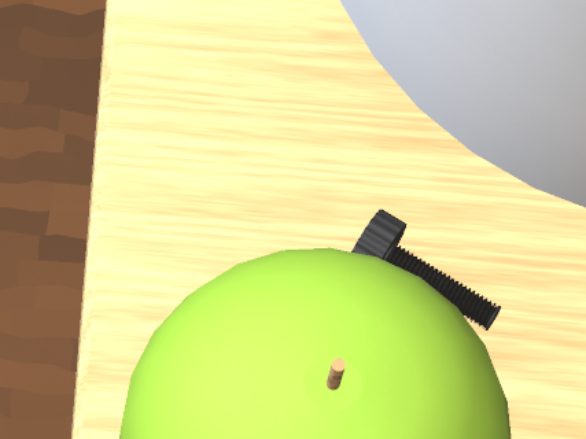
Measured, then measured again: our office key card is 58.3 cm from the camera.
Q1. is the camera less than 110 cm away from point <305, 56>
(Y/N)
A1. Y

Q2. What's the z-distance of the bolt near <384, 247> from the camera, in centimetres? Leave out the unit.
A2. 84.7

